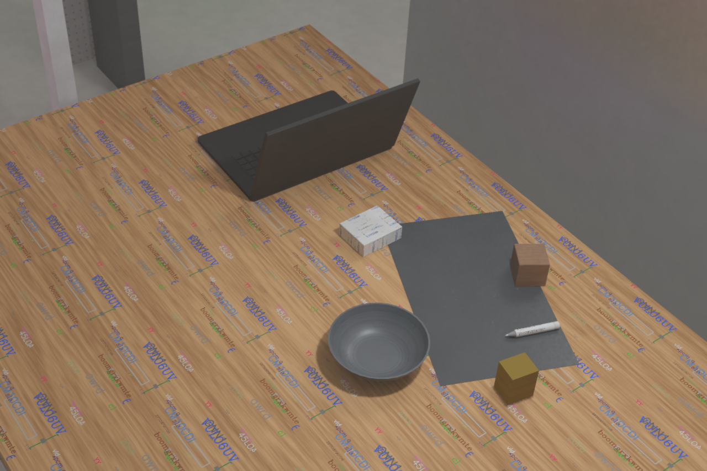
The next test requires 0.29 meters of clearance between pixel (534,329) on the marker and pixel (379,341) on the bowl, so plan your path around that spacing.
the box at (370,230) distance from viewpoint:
1.92 meters.
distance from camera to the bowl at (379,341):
1.76 meters.
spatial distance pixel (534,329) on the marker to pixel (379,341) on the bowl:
0.26 meters.
